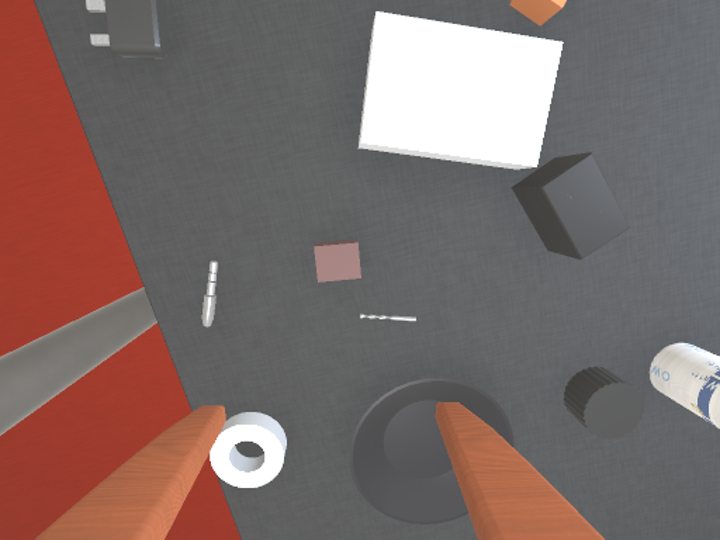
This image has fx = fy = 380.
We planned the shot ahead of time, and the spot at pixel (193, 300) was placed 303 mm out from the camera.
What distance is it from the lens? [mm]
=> 303
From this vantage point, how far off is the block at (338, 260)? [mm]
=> 280
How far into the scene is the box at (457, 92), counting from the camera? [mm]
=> 251
